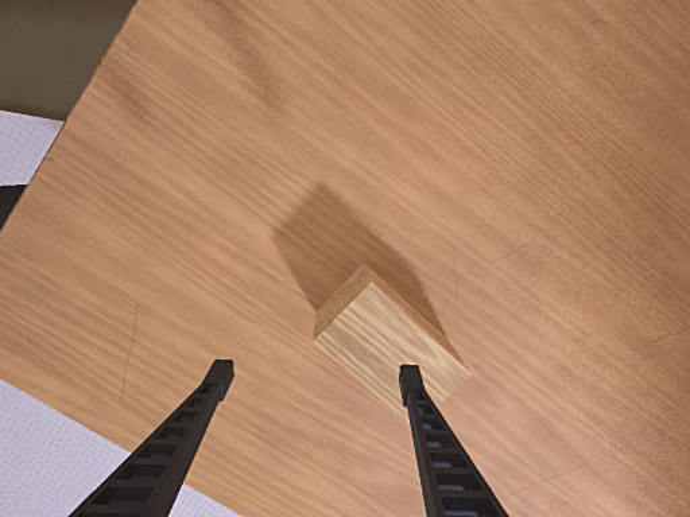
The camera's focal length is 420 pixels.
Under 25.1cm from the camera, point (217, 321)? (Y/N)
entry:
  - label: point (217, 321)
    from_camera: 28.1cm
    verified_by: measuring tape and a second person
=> N
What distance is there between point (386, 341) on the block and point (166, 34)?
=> 21.7cm
